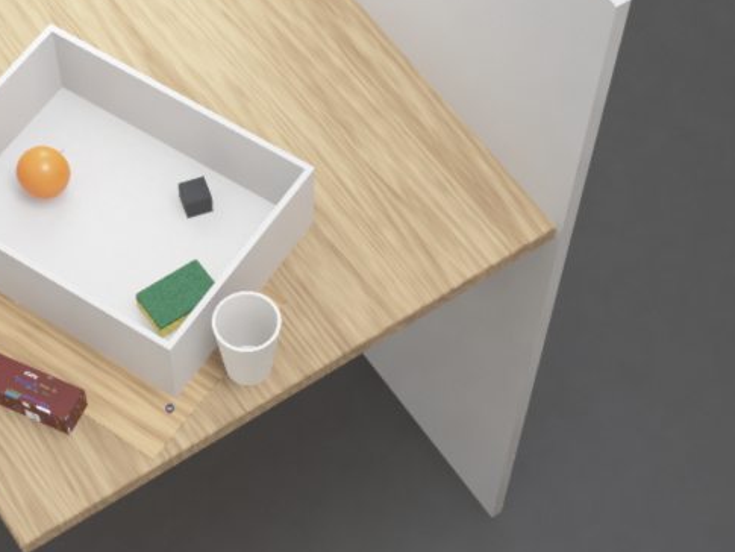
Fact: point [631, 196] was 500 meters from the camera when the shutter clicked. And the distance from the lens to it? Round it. It looks closer to 3.3 meters, so I'd double-check that 500 meters.
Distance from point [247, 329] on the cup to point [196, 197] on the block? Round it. 0.2 meters
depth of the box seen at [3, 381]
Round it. 2 meters
